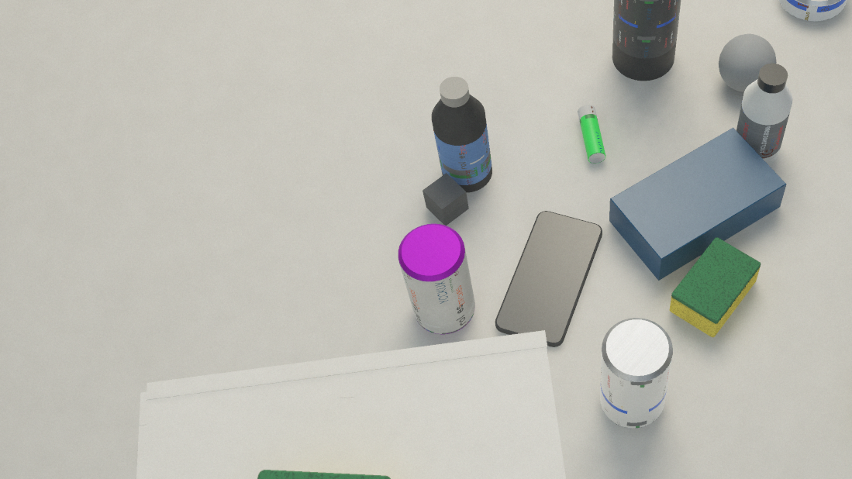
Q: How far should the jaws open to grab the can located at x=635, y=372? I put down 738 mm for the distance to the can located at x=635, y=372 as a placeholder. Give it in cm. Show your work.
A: Depth ≈ 101.1 cm
Endpoints: (601, 371), (669, 374)
Span in pixels = √((669 − 601)² + (374 − 371)²) = 68 px
Focal length ≈ 1090 px
Physical span = depth × span in pixels / focal length = 101.1 × 68 / 1090 = 6.3 cm
